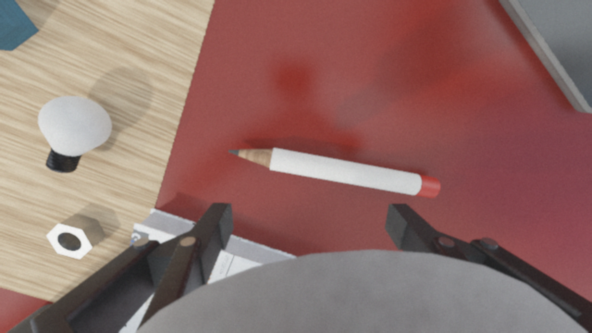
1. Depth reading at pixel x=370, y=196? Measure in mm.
Somewhere near 166 millimetres.
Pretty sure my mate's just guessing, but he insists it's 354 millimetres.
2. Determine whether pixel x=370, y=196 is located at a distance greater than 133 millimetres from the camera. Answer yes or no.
Yes
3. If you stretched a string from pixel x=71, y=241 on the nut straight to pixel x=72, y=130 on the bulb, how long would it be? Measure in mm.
100 millimetres or so.
